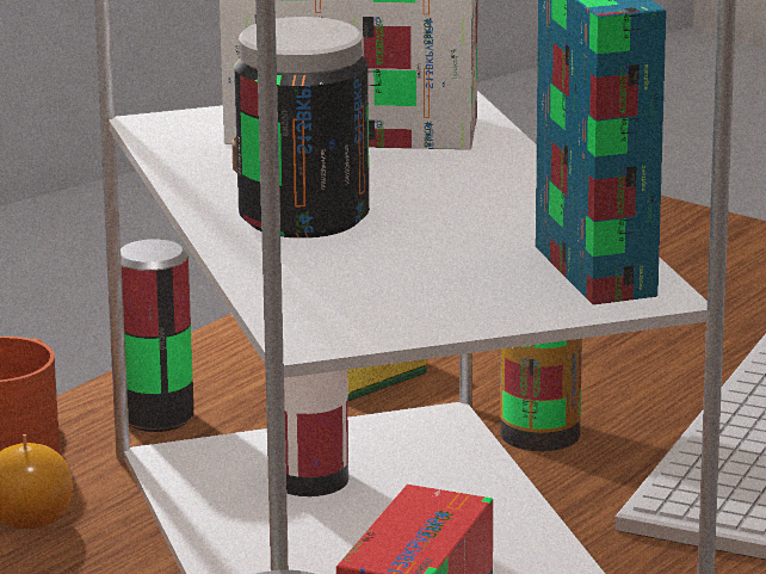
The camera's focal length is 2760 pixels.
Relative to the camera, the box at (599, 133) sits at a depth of 5ft.
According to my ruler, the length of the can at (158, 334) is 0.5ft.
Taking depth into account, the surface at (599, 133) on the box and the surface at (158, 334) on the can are 2ft apart.
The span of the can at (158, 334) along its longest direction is 0.5ft.
